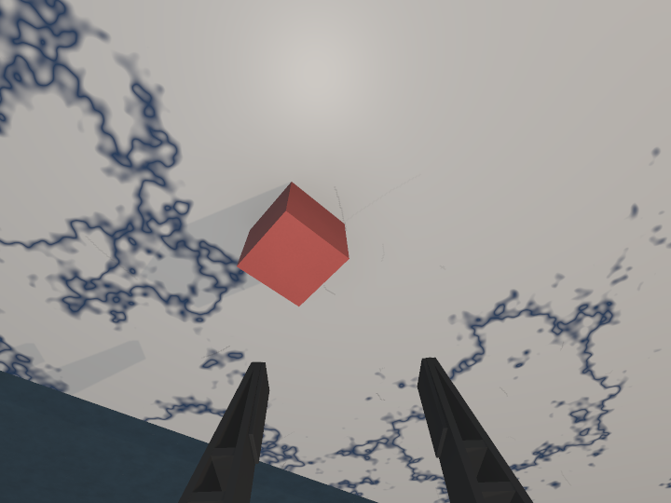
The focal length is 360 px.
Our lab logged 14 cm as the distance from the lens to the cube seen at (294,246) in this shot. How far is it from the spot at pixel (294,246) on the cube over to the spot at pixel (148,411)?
17.6 cm

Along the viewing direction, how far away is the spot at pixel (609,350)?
22.2 cm from the camera.

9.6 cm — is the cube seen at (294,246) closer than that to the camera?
no

